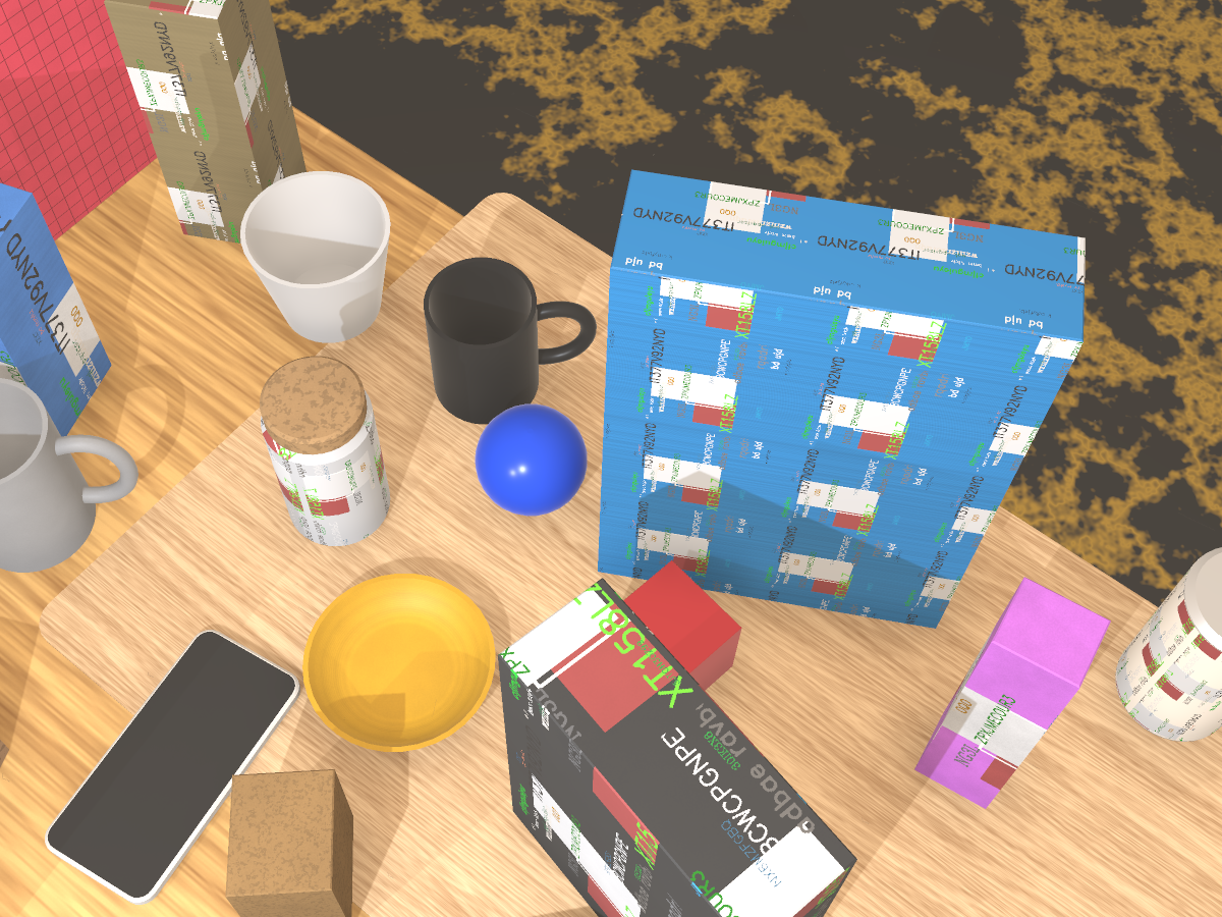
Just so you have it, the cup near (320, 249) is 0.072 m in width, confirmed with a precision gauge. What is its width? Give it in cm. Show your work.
Physical size = 7.2 cm (your figure)
There's nothing to calculate: the width is 7.2 cm.
